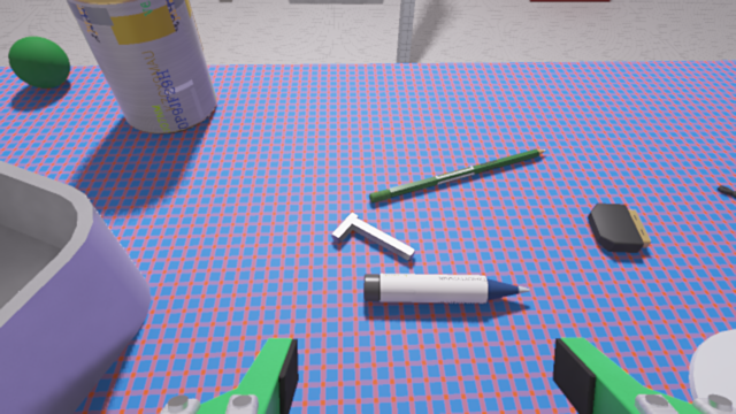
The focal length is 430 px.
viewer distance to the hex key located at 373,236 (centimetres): 27.3
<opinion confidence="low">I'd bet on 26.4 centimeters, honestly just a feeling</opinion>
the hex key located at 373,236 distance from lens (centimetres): 27.3
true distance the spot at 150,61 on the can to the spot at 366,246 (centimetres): 19.6
